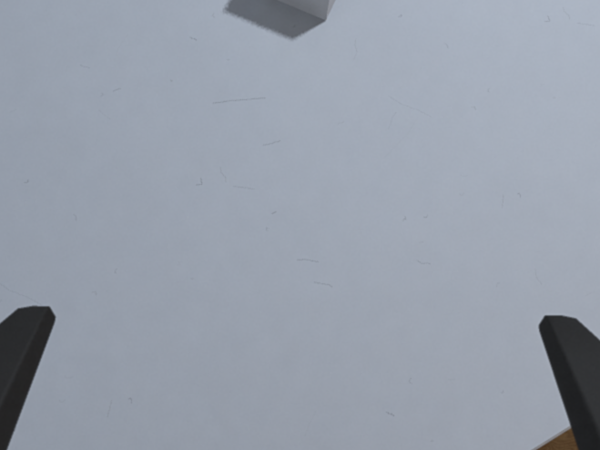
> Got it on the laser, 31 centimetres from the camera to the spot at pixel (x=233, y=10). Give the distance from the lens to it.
31 centimetres
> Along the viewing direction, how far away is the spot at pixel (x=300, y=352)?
around 27 centimetres
